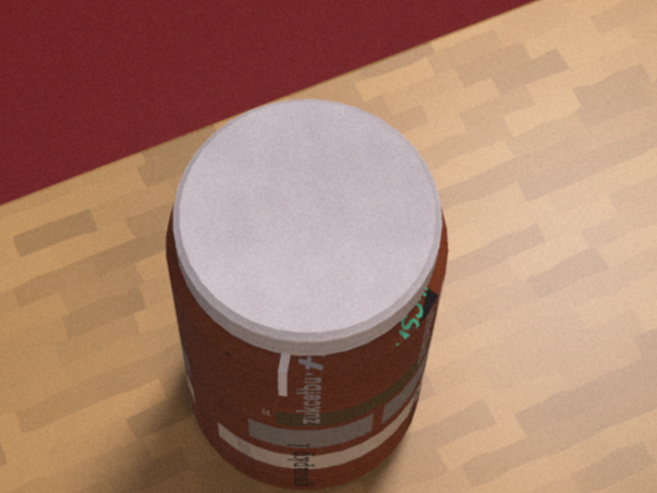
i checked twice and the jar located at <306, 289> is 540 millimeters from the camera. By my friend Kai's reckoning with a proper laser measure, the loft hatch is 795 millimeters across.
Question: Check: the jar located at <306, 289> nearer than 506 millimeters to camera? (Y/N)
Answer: N.

